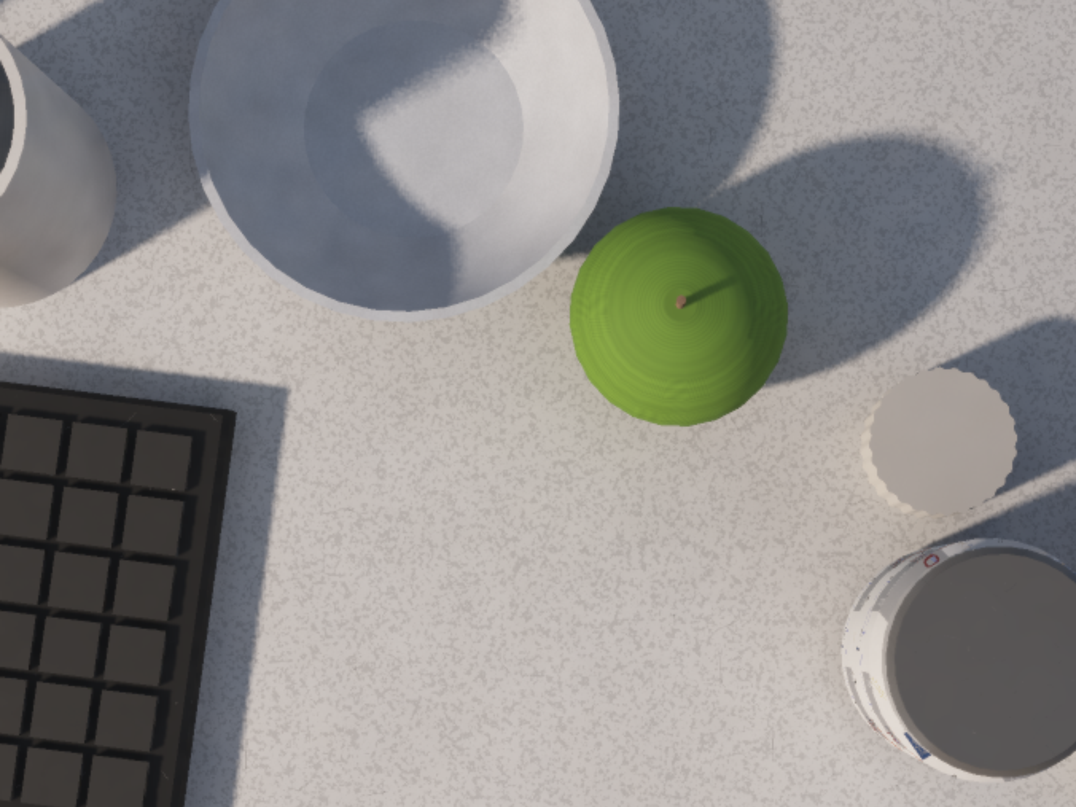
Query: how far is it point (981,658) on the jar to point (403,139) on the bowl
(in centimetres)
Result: 24.3 centimetres
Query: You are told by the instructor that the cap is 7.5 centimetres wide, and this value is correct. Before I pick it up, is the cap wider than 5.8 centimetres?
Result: Yes
